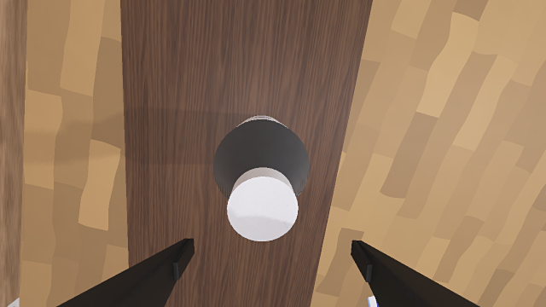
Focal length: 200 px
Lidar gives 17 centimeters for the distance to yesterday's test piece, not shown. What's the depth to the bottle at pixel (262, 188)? 8.1 centimeters
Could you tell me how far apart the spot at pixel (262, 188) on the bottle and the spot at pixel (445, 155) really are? 33.9 centimeters
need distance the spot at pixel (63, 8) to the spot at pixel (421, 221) 56 centimeters
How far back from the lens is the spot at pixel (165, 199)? 28.2 centimeters
